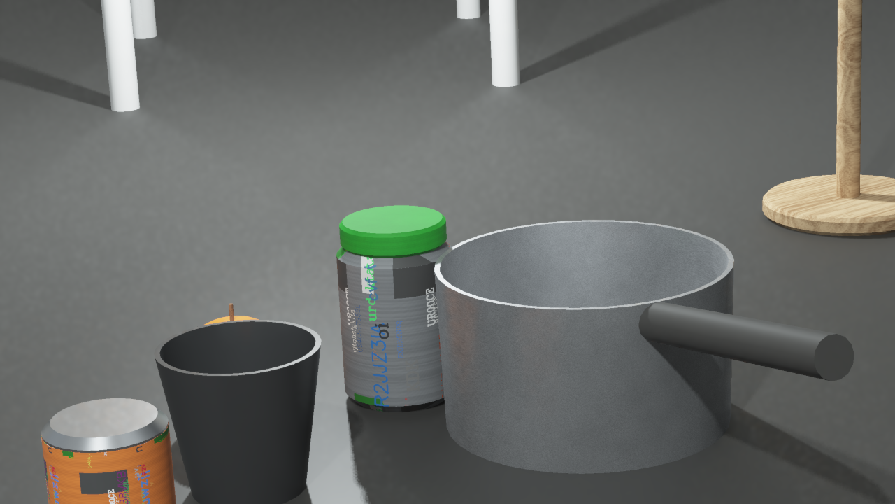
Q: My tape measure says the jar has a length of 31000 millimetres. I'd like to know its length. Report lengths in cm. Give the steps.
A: 31000 millimetres can't be right, so I'll go by the picture.
Distance from the camera ≈ 123.1 cm
Edges: (386, 411), (396, 206)
Size in the image = √((396 - 386)² + (411 - 206)²) = 205 px
Focal length ≈ 2070 px
Physical size = distance from the camera · size in the image / focal length = 123.1 · 205 / 2070 = 12.2 cm
